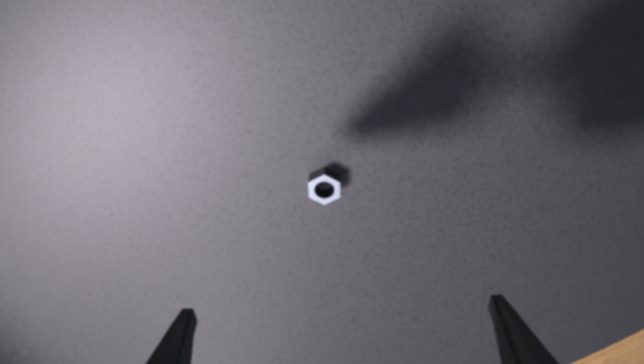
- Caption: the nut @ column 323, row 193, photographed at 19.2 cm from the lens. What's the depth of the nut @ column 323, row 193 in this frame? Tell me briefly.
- Depth: 19.2 cm.
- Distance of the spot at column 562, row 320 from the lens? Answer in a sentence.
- That's 24.7 cm.
